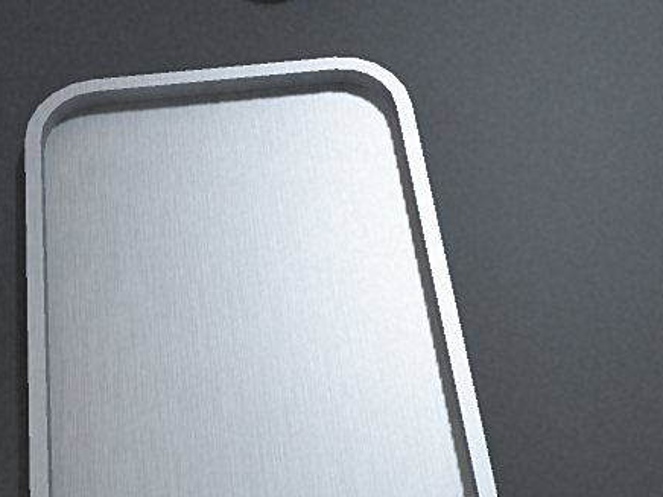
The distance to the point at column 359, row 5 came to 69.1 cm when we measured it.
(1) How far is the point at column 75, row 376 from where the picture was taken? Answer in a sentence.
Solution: That's 56.6 cm.
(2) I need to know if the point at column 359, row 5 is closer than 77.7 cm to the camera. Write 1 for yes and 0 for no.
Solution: 1
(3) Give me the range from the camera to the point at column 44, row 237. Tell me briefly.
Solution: 59.8 cm from the camera.
